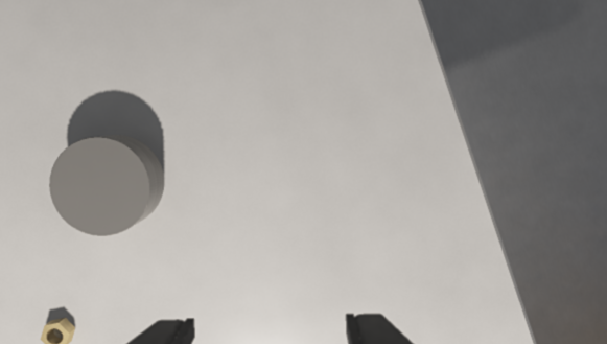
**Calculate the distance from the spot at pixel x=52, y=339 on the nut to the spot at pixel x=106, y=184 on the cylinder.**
0.09 m

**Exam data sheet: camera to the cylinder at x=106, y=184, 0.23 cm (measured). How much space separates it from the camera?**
About 0.23 m, going by the photo. Is 0.23 cm a typo?

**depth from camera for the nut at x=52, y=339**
0.25 m

